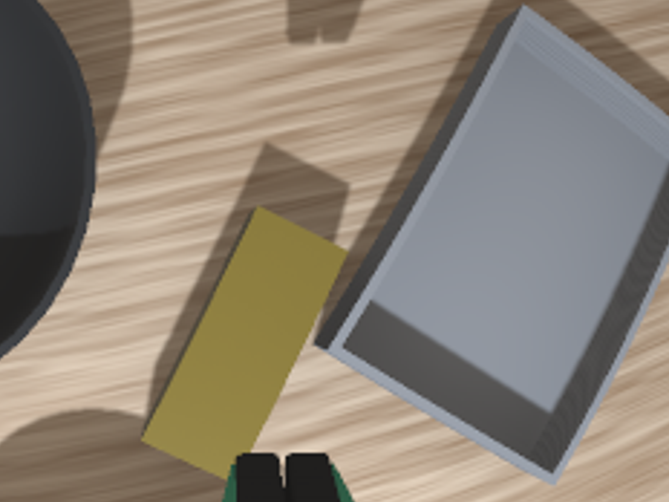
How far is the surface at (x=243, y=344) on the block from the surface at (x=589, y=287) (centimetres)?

~13.6 cm

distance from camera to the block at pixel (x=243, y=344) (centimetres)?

~22.8 cm

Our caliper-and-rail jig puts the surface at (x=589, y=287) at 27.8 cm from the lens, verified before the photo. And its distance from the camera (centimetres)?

27.8 cm

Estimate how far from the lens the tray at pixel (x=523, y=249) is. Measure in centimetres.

~27.2 cm

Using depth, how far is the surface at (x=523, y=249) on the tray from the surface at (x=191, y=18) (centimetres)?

~14.6 cm

